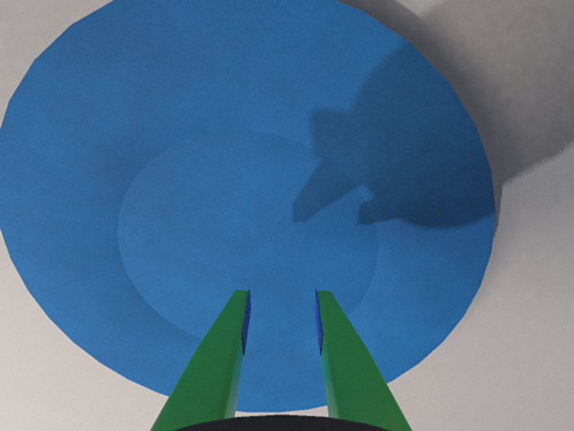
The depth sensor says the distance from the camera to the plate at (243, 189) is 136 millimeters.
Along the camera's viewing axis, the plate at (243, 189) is 136 millimeters out.
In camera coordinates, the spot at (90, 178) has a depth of 131 millimeters.
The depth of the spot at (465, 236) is 134 millimeters.
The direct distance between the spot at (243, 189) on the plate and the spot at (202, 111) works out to 37 millimeters.
